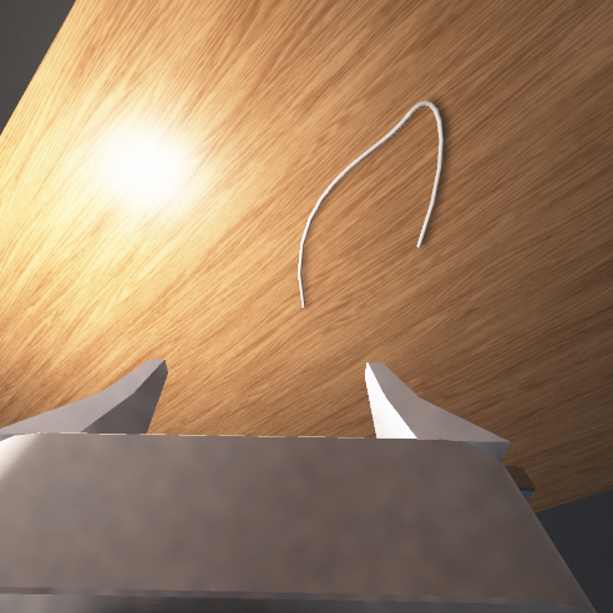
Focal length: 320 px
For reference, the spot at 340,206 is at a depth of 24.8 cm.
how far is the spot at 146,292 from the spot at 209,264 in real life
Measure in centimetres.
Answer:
7.2
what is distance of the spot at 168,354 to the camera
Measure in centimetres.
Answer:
32.3
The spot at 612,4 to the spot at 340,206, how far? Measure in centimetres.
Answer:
18.7
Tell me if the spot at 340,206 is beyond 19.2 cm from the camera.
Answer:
Yes.
